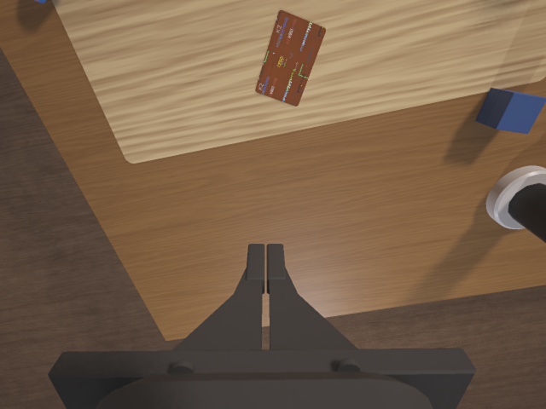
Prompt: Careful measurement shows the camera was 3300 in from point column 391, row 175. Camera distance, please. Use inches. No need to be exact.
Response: I think there's been a mix-up: it looks like 16 in, not 3300 in.

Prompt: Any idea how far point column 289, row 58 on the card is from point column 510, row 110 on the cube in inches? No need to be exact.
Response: It comes to 10 in.

